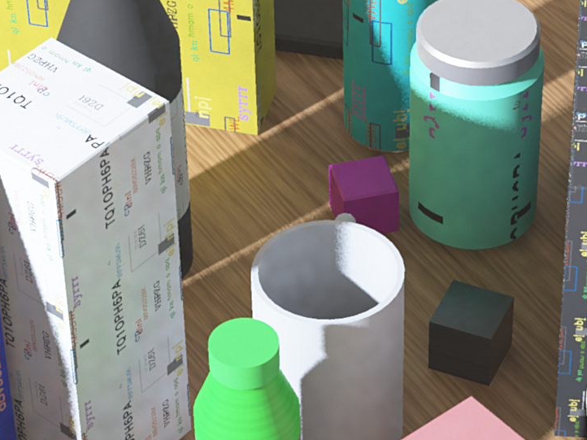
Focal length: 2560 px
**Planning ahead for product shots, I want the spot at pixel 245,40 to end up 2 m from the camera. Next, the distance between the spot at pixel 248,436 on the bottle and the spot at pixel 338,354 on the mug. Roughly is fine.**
Roughly 0.07 m.

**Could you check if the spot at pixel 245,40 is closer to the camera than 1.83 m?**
yes

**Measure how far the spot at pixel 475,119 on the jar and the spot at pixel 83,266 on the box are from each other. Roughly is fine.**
My estimate is 0.25 m.

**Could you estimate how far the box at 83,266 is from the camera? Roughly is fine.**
Its depth is about 1.09 m.

